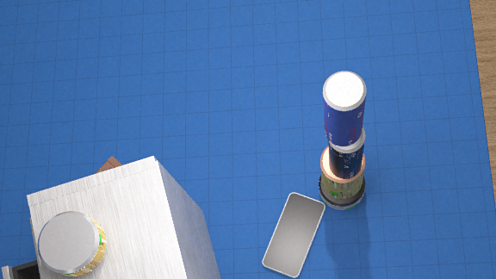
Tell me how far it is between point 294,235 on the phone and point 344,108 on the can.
41.9 centimeters.
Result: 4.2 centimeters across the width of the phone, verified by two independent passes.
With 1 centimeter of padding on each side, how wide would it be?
6.2 centimeters.
